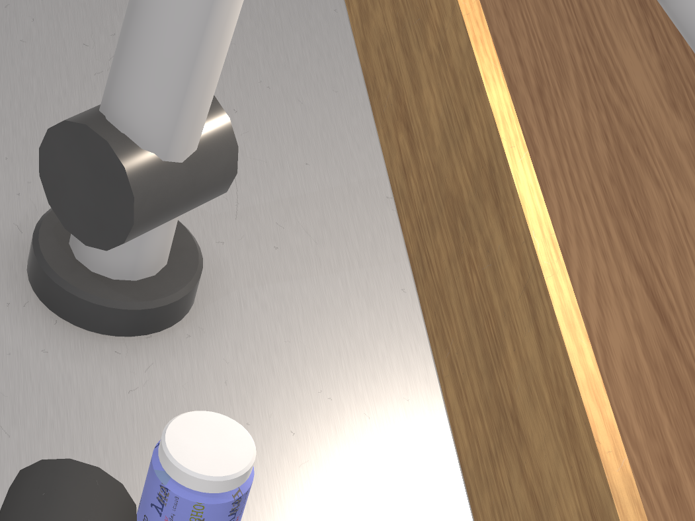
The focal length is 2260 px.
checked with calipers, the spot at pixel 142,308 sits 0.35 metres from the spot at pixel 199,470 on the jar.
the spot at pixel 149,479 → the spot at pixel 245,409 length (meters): 0.29
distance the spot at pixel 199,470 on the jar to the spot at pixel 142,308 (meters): 0.35
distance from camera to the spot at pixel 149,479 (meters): 1.74
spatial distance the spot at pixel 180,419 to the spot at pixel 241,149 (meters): 0.61
